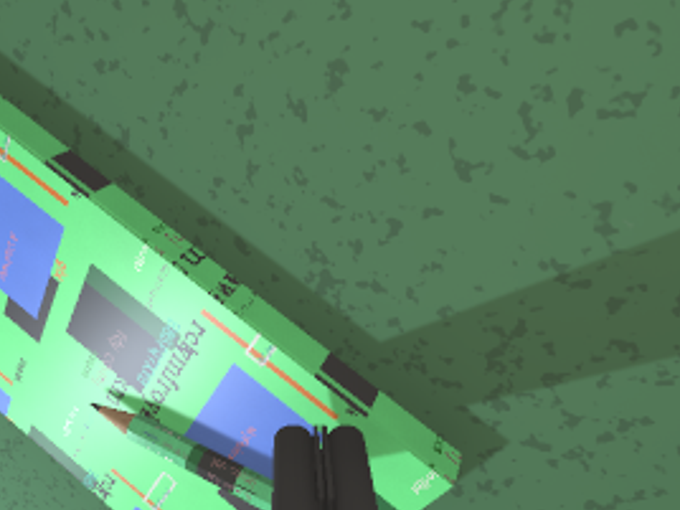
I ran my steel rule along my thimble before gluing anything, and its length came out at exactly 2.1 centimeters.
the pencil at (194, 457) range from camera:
19.2 centimeters.
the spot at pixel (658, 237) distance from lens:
12.6 centimeters.
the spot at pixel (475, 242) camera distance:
14.1 centimeters.
